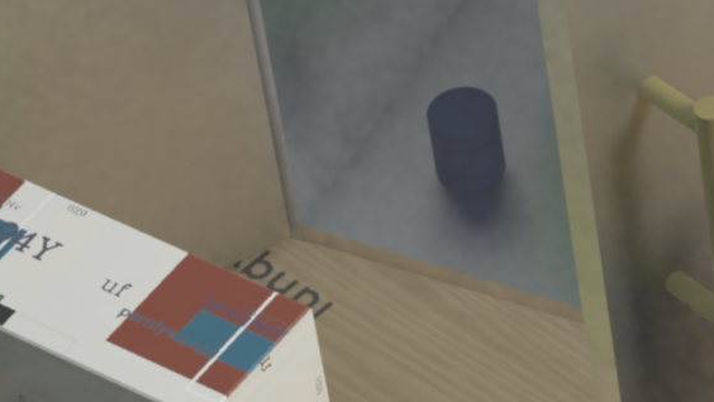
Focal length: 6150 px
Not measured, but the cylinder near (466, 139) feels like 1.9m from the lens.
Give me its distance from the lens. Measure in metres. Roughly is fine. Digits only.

2.3

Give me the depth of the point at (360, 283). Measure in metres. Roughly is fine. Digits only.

2.3

